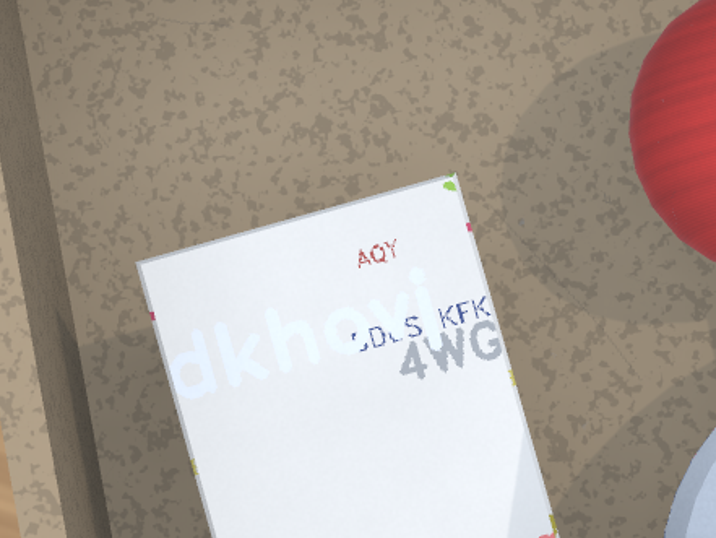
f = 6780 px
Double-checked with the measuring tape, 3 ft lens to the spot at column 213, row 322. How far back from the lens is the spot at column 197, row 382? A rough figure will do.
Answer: approximately 3 ft
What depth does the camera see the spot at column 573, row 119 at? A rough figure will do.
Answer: approximately 3 ft
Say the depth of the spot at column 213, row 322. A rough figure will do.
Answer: 3 ft
